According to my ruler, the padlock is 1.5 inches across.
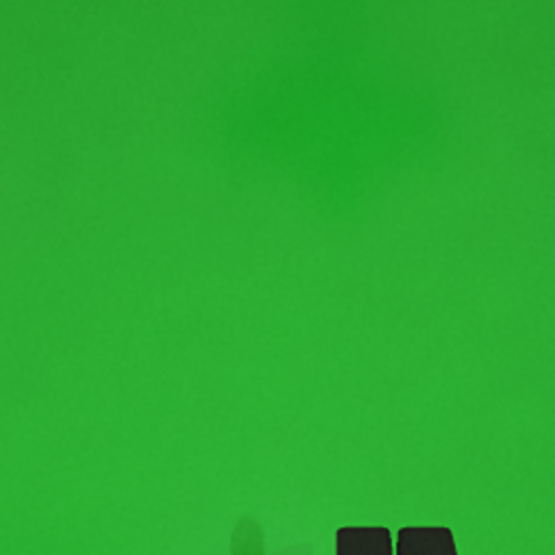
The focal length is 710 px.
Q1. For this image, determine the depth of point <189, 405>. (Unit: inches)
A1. 8.8

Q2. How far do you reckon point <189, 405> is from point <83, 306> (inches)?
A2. 1.7

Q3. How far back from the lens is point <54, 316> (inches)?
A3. 8.4

